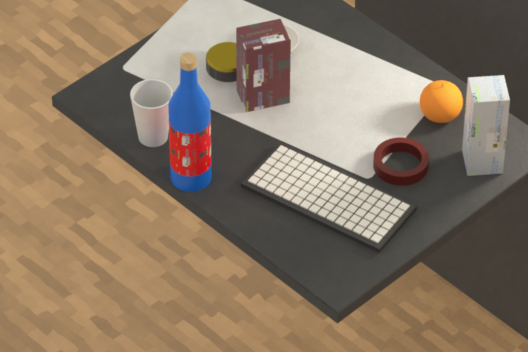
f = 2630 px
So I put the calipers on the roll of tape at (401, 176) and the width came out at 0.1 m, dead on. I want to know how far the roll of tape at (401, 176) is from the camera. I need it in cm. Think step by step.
True size = 10.0 cm (from the question)
Edges: (373, 161), (428, 161)
Size in pixels = 428 - 373 = 55 px
Depth = focal length * true size / size in pixels = 2630 * 10.0 / 55 = 478.2 cm
